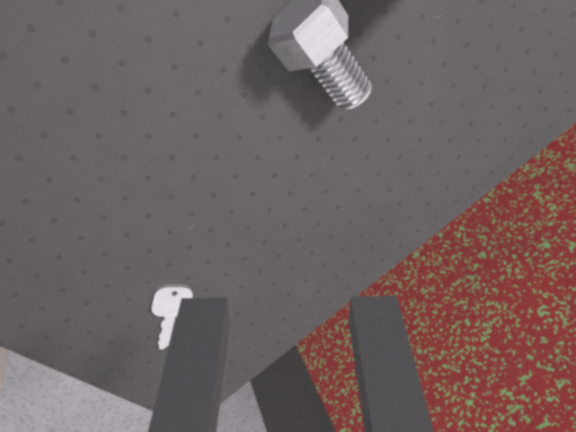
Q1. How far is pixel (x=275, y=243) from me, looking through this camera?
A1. 28.6 cm

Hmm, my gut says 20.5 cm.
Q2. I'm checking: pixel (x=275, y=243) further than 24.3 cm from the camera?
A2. yes

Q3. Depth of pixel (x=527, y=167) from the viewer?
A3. 72.9 cm

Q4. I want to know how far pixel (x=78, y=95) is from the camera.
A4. 20.4 cm

